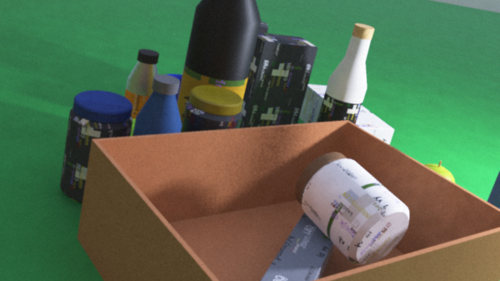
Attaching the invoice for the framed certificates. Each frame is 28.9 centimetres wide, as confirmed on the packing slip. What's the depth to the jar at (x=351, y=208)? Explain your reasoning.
Actual span ~ 8.1 cm
Opposite edges: (324, 233), (377, 181)
Span in pixels = sqrt((377 - 324)**2 + (233 - 181)**2) = 74 px
Focal length ~ 580 px
Depth = focal length * actual span / span in pixels = 580 * 8.1 / 74 = 63.5 cm
